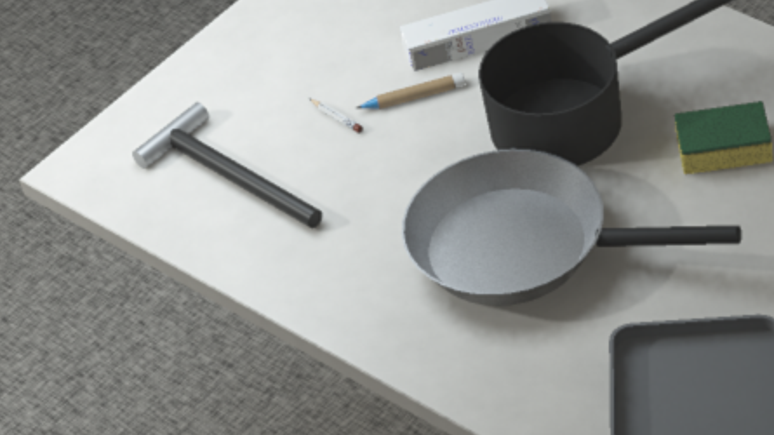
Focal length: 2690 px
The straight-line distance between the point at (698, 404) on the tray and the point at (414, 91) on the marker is 0.6 meters.
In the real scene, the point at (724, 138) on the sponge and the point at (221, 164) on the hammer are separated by 0.6 meters, point to point.
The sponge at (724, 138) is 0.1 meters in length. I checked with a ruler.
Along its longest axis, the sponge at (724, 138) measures 0.1 meters.
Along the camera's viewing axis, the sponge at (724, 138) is 3 meters out.
